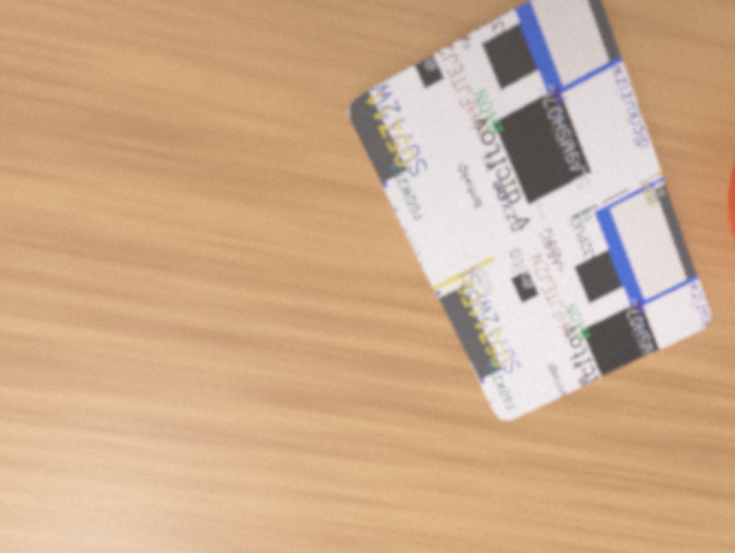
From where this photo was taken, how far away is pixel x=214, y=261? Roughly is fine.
about 16 cm
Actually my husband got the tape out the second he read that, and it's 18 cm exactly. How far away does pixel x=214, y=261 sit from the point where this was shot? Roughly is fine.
18 cm
